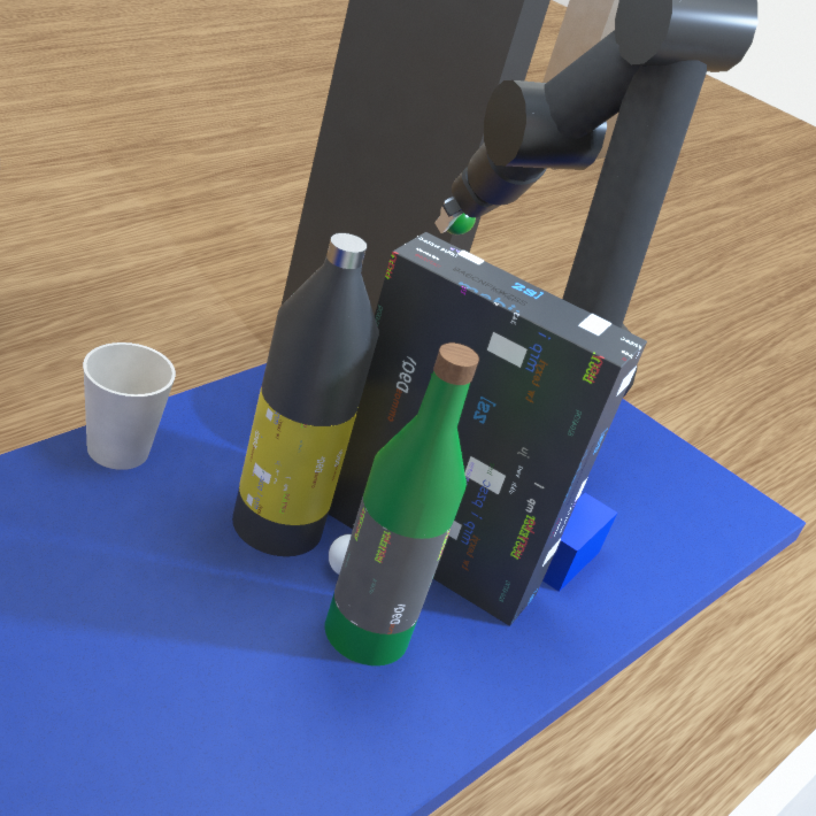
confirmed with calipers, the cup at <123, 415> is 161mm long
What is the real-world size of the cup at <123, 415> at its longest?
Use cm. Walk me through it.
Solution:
Physical span ≈ 16.1 cm, as given
There's nothing to calculate: the length is 16.1 cm.
